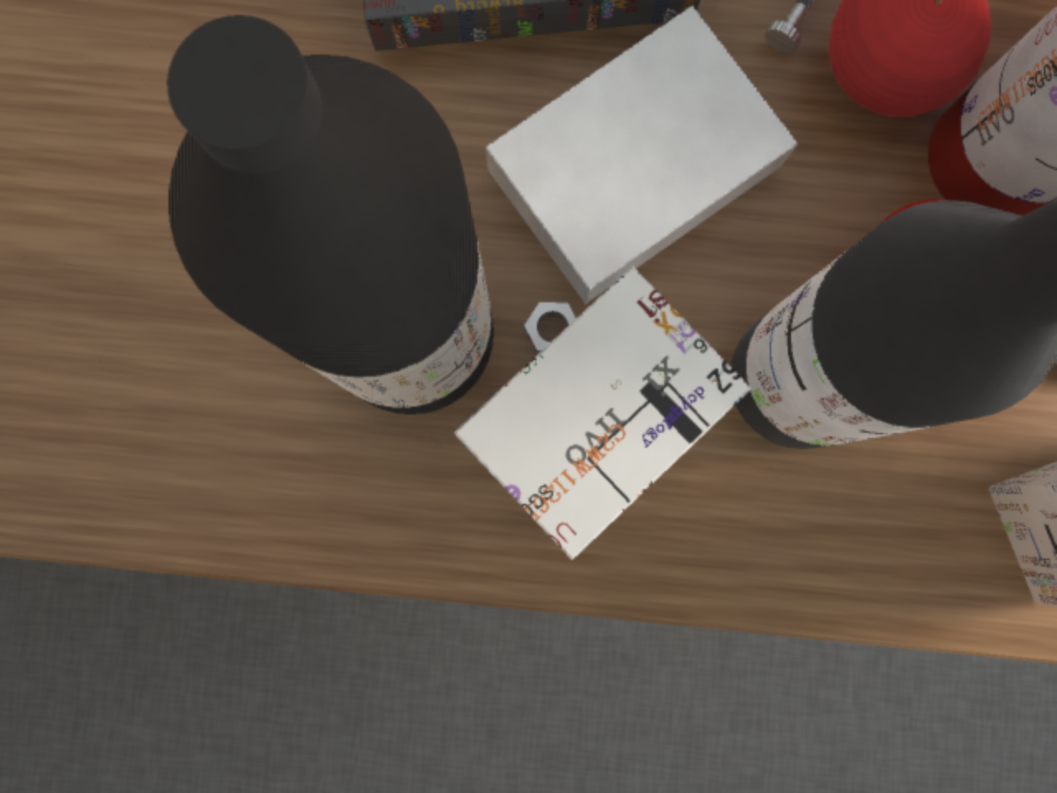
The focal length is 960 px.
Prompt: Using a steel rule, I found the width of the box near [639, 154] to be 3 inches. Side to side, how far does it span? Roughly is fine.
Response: 3 inches

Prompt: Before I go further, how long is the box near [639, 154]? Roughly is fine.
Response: about 4 inches

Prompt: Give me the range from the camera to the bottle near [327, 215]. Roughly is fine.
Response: about 8 inches

